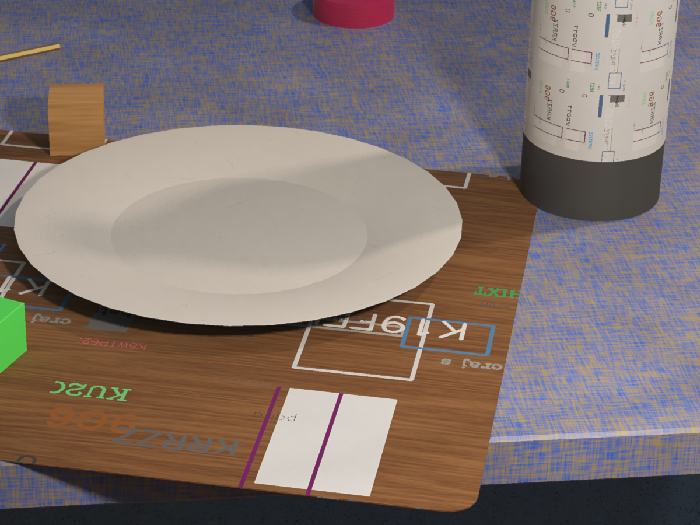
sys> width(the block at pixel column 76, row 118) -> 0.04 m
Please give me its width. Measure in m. 0.04 m
